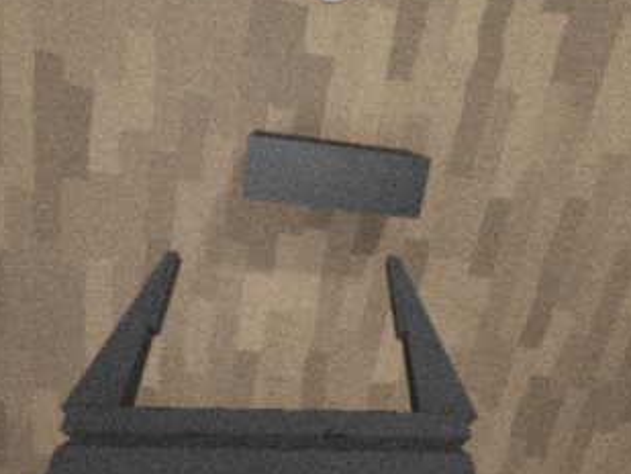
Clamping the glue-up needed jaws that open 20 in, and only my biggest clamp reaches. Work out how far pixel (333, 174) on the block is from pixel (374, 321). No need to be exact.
~4 in.
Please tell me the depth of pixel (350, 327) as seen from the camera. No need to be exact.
~10 in.
